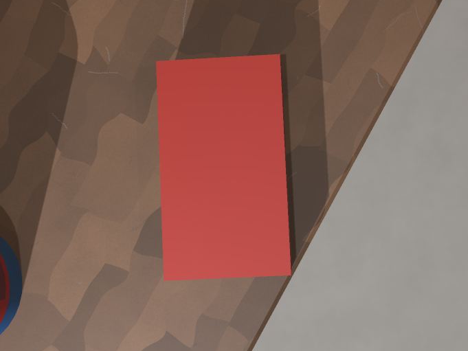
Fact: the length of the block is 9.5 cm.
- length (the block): 9.5 cm
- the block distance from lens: 31.4 cm
